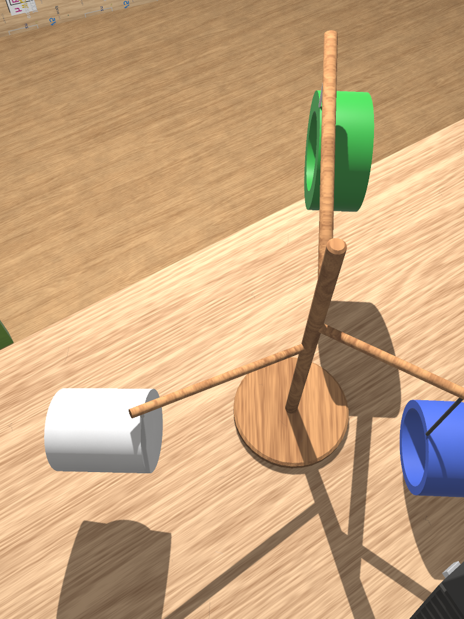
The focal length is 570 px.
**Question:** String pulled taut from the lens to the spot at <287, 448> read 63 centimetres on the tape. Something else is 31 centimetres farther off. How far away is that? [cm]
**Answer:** 94 centimetres

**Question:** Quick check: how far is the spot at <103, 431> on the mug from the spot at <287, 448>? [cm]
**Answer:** 24 centimetres

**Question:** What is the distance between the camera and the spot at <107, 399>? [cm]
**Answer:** 47 centimetres

